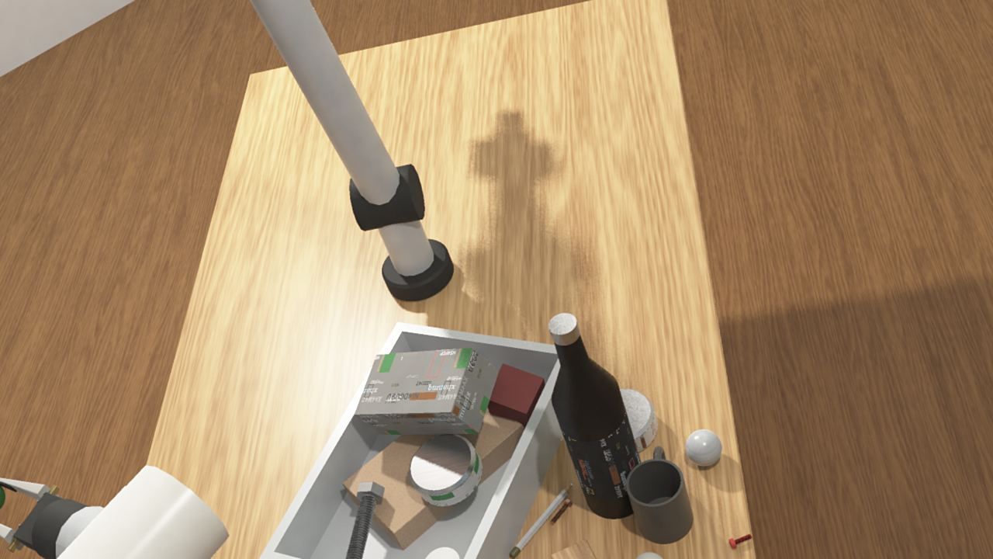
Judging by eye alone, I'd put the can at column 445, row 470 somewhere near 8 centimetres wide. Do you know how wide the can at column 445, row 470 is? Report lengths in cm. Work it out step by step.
Depth ≈ 147.4 cm
Edges: (416, 489), (475, 450)
Apparent span = √((475 - 416)² + (489 - 450)²) = 71 px
Focal length ≈ 1240 px
Actual span = depth · apparent span / focal length = 147.4 · 71 / 1240 = 8.4 cm
